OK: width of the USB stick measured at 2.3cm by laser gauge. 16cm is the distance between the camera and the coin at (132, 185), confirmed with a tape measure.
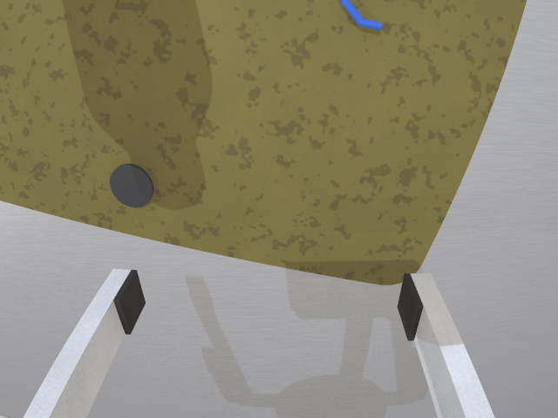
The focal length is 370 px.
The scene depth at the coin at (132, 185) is 16cm.
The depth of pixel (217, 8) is 12.3cm.
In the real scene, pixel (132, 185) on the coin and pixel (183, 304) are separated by 7.5cm, point to point.
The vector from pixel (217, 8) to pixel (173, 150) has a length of 6.1cm.
